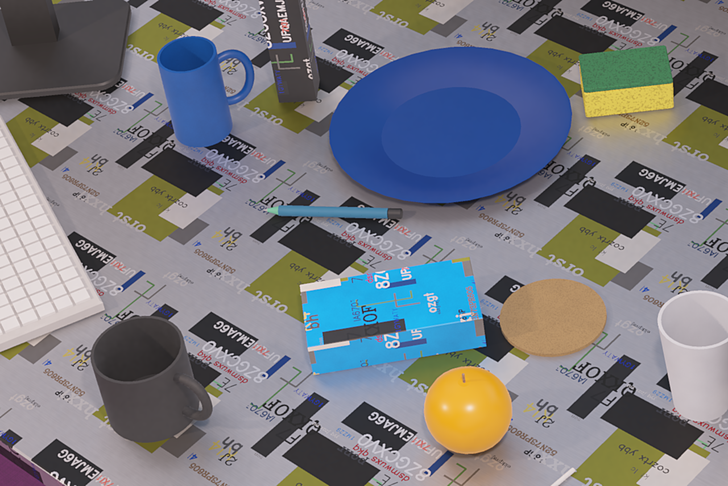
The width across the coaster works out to 10 centimeters.
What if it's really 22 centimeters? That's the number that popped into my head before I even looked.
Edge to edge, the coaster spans 10 centimeters.
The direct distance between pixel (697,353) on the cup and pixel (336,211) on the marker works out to 49 centimeters.
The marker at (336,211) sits 221 centimeters from the camera.
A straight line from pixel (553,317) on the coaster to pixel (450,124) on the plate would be 32 centimeters long.
